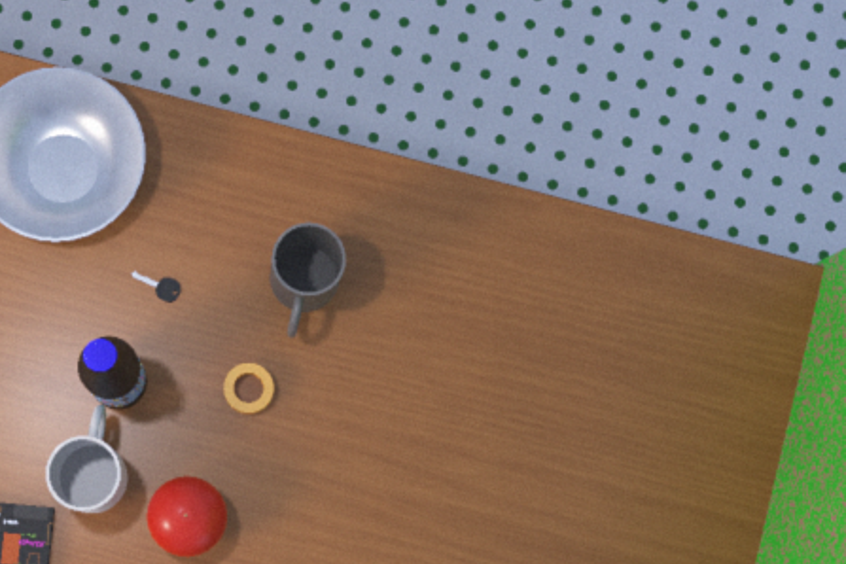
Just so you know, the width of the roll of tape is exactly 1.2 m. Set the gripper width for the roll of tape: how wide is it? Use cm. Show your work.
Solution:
1.2 m can't be right, so I'll go by the picture.
Distance from the camera: about 169.1 cm
Edges: (230, 370), (265, 405)
Apparent size = sqrt((265 - 230)^2 + (405 - 370)^2) = 49 px
Focal length: about 1620 px
Actual size = distance from the camera * apparent size / focal length = 169.1 * 49 / 1620 = 5.1 cm
